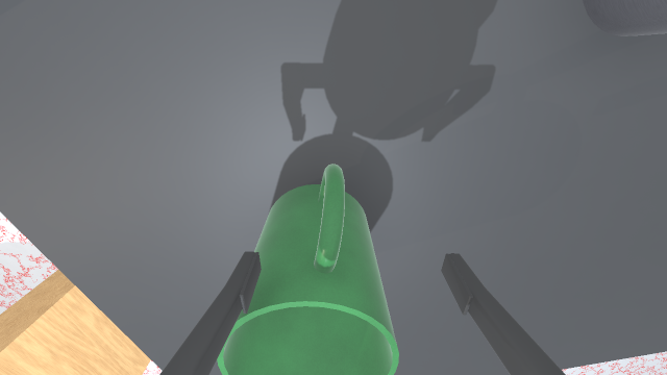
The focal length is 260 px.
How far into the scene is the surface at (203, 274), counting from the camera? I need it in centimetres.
24 centimeters.

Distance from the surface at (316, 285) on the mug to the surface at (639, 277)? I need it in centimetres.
33.9 centimeters.

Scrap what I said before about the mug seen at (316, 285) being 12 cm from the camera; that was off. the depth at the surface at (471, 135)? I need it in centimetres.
18.6 centimeters.

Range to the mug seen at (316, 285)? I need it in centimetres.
11.1 centimeters.

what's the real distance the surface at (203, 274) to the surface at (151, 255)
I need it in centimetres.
4.7 centimeters.

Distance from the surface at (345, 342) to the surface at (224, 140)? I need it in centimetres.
16 centimeters.

